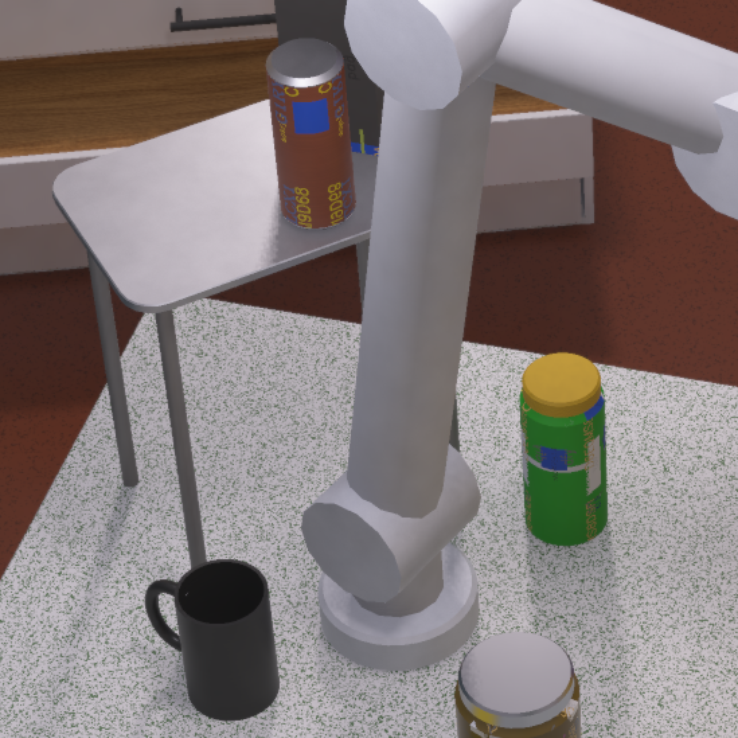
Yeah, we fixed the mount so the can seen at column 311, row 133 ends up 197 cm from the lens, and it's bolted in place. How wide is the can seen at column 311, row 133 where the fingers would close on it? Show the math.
Distance = 197.0 cm, as given
Edge pixels: (274, 137), (349, 130)
Size in pixels = √((349 - 274)² + (137 - 130)²) = 75 px
Focal length ≈ 3550 px
Actual size = distance × size in pixels / focal length = 197.0 × 75 / 3550 = 4.2 cm
